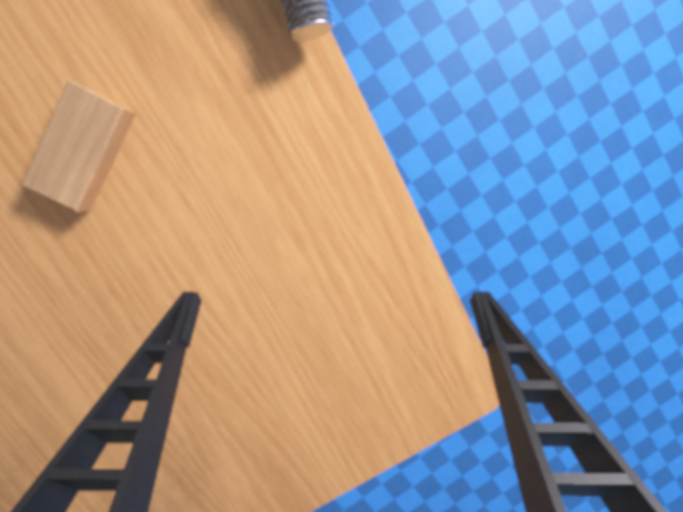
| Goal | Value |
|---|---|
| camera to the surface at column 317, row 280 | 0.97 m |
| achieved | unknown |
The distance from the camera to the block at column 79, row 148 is 0.21 m.
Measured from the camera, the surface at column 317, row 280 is 0.26 m away.
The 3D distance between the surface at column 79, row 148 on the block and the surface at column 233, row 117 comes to 0.09 m.
